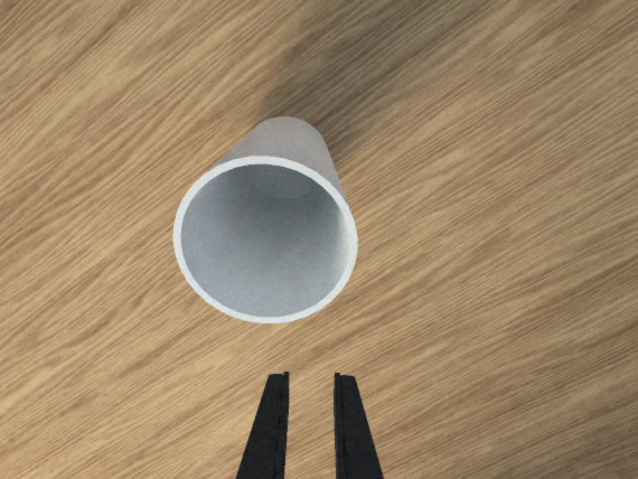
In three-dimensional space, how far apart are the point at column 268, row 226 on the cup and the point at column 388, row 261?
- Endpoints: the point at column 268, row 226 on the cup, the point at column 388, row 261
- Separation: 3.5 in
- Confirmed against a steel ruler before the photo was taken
3.5 in
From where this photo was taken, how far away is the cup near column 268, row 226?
11.7 in
